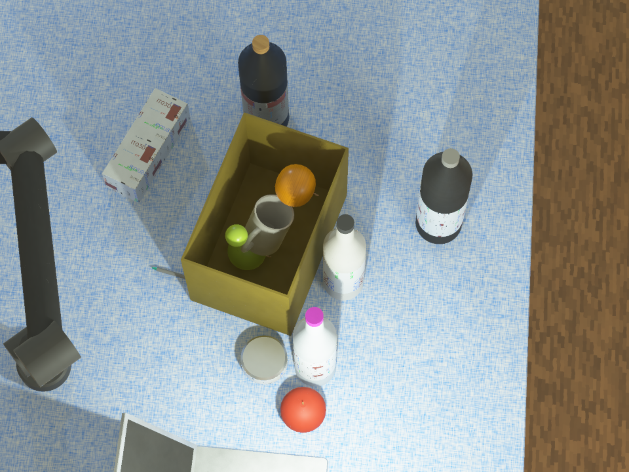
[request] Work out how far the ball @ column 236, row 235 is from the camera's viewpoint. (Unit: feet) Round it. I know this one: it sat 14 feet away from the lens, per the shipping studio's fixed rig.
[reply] 14 feet.
